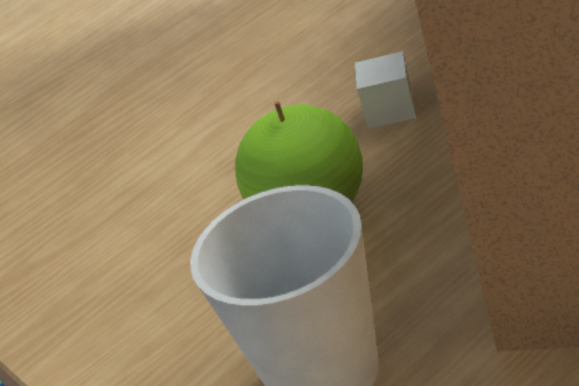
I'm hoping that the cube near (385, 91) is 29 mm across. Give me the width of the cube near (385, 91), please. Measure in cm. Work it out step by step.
Distance from the camera ≈ 60.1 cm
Opposite edges: (358, 96), (409, 84)
Span in pixels = √((409 - 358)² + (96 - 84)²) = 52 px
Focal length ≈ 1150 px
Actual span = distance from the camera × span in pixels / focal length = 60.1 × 52 / 1150 = 2.7 cm
